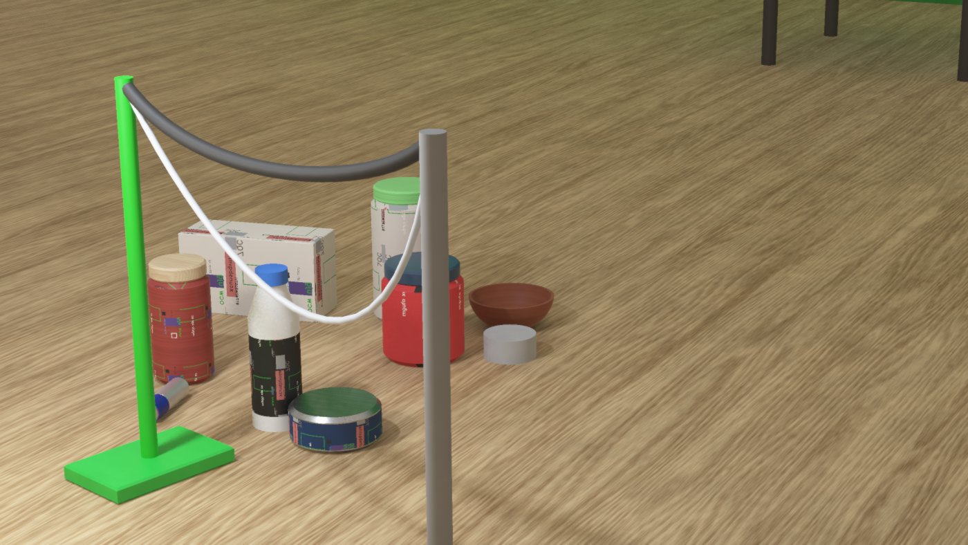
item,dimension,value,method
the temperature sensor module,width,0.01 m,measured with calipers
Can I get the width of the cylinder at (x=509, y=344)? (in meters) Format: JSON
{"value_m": 0.05}
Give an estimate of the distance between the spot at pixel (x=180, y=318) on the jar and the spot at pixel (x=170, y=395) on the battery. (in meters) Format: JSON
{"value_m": 0.09}
